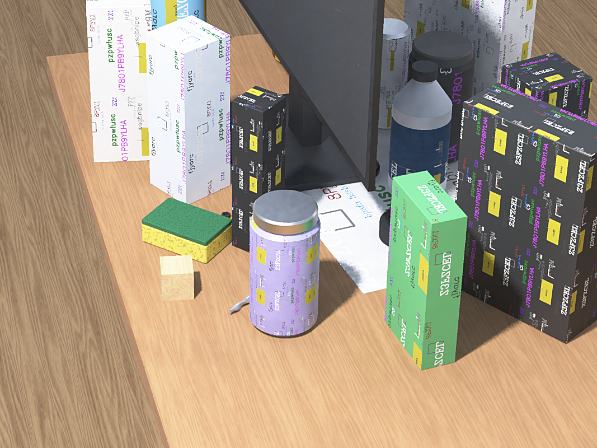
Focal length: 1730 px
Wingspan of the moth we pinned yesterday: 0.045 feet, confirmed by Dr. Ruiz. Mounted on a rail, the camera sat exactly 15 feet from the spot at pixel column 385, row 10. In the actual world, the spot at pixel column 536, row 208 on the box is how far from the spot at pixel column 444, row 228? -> Straight line: 0.5 feet.
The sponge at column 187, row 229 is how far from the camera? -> The camera is 7.3 feet from the sponge at column 187, row 229.
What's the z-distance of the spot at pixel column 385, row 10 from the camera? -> The depth is 15 feet.
